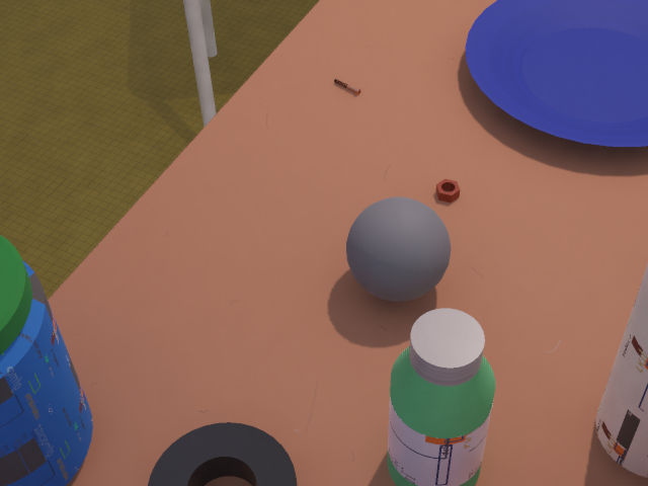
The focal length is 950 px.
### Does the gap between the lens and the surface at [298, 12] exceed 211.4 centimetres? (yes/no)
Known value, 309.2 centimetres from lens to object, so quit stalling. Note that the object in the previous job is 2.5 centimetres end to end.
Yes

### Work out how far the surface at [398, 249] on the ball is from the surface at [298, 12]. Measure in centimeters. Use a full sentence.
As the crow flies, the surface at [398, 249] on the ball to the surface at [298, 12] is 256.1 centimetres.

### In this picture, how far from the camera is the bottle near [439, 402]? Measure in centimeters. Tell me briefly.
The bottle near [439, 402] sits 51.8 centimetres from the camera.

